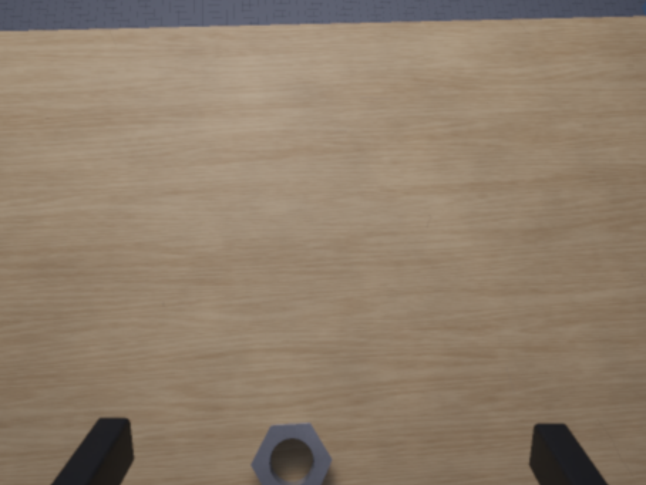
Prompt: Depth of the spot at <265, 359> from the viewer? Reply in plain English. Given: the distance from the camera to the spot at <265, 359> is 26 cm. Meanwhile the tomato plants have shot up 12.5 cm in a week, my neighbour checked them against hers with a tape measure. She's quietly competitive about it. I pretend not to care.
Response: The spot at <265, 359> has a depth from the camera of 26 cm.

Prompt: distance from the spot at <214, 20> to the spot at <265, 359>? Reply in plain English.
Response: As the crow flies, the spot at <214, 20> to the spot at <265, 359> is 93.6 cm.

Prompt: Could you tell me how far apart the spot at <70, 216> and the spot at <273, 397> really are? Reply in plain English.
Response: As the crow flies, the spot at <70, 216> to the spot at <273, 397> is 14.4 cm.

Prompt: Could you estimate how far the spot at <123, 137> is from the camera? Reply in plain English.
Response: The spot at <123, 137> sits 29.3 cm from the camera.

